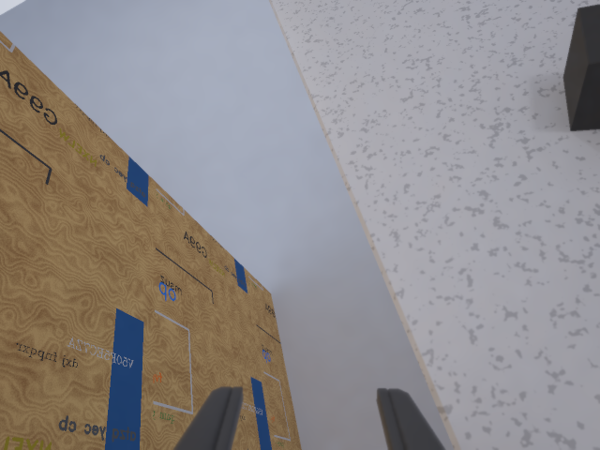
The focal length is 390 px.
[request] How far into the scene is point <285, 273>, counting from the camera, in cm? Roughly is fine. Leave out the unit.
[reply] 102
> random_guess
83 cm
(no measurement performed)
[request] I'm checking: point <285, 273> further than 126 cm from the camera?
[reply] No.
